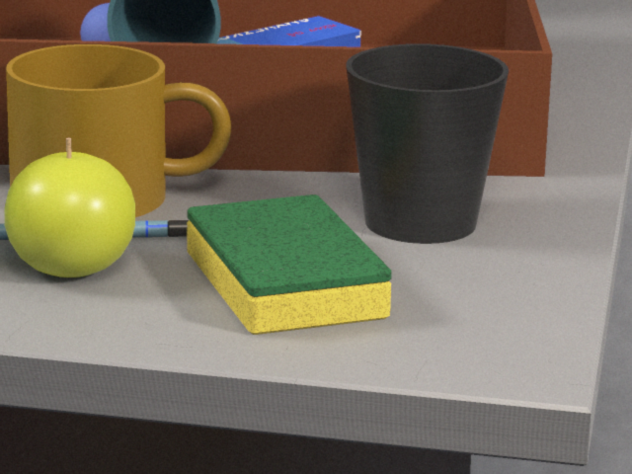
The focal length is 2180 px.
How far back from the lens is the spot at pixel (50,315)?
Approximately 107 cm.

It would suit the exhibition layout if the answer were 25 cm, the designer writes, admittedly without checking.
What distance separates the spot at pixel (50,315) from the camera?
Approximately 107 cm.

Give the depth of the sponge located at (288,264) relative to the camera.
Approximately 107 cm.

